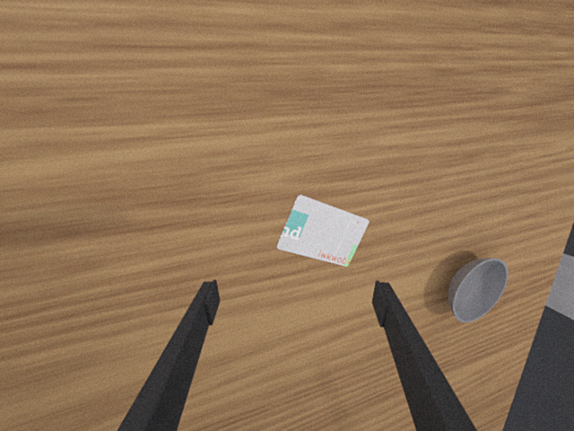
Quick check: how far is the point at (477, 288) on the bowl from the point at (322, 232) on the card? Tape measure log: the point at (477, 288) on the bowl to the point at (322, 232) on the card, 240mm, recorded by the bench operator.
240mm.

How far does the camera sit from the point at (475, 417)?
465mm.

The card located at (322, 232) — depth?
234mm.

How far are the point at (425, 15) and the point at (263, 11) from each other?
128mm.

